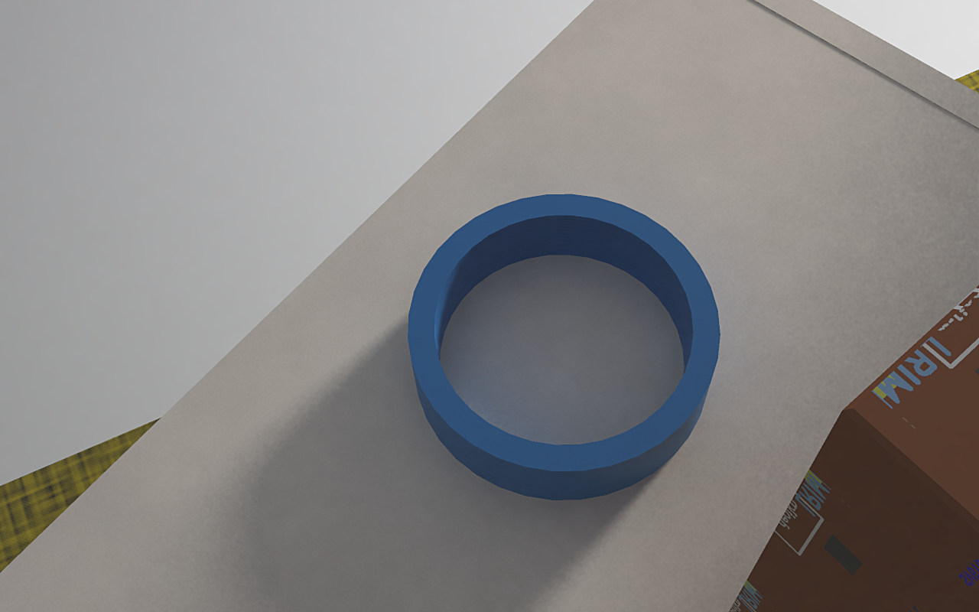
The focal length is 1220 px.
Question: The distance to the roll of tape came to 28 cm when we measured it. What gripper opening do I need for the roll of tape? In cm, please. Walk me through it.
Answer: Distance ≈ 28.0 cm (your figure)
Endpoints: (409, 347), (718, 347)
Apparent span = 718 − 409 = 309 px
Real span = distance × apparent span ÷ focal length = 28.0 × 309 ÷ 1220 = 7.1 cm
